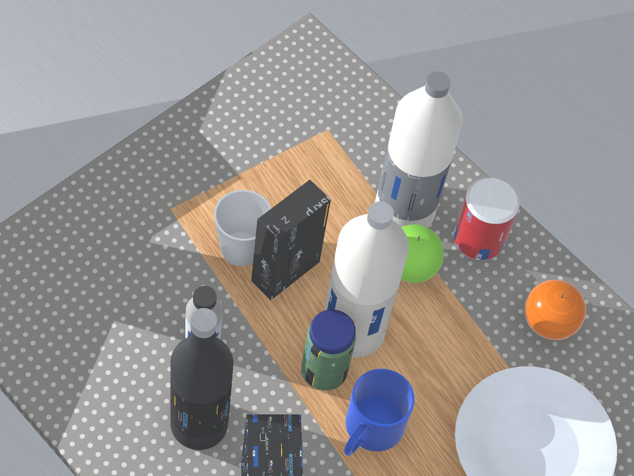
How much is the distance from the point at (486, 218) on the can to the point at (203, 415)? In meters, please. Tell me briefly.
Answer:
They're about 0.48 m apart.
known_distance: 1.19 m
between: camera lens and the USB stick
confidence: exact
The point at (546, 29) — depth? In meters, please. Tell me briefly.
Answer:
Close to 3.41 m.
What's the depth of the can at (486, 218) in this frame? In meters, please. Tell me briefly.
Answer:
It's roughly 2.03 m from the lens.
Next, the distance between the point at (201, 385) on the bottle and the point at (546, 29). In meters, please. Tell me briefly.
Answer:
1.87 m
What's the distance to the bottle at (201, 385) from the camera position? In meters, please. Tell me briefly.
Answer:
That's 1.78 m.
